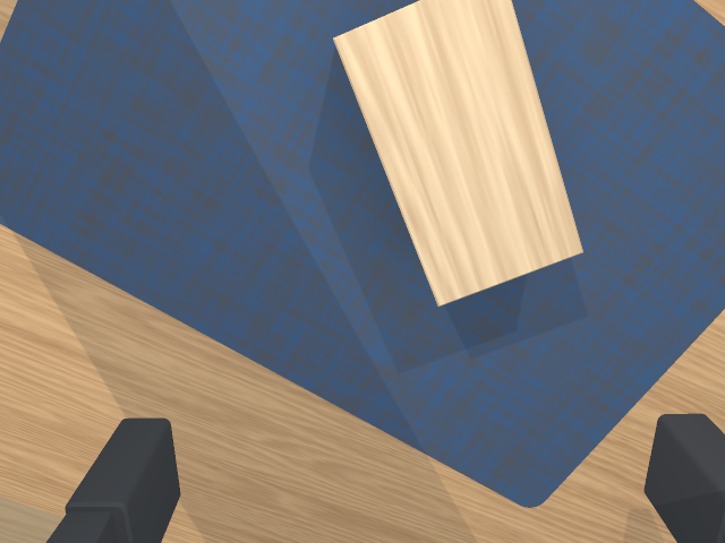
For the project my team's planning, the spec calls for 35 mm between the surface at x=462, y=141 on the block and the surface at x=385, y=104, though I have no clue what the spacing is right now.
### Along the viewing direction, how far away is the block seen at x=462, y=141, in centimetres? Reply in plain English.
The depth is 19.6 centimeters.

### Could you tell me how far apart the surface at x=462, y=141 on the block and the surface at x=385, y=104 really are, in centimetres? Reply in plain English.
2.9 centimeters

